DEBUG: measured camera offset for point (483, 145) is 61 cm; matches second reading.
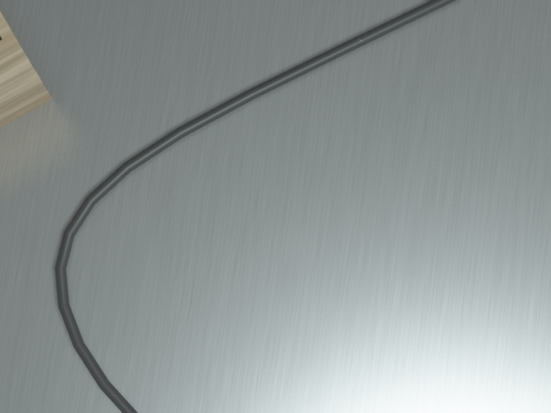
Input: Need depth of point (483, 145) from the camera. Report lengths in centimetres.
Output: 61 cm
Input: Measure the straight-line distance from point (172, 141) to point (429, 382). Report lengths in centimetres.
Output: 16 cm
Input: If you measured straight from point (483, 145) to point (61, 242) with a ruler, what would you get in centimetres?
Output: 20 cm
